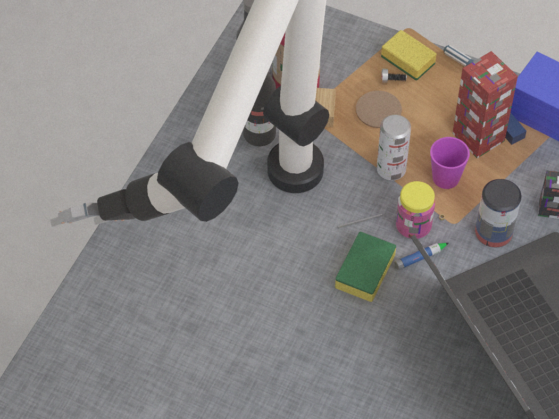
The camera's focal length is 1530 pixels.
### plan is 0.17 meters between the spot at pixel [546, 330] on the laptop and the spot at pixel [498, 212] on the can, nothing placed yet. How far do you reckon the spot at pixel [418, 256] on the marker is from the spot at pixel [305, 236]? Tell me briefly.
It comes to 0.2 meters.

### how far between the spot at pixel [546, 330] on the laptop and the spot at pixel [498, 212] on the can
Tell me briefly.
Close to 0.21 meters.

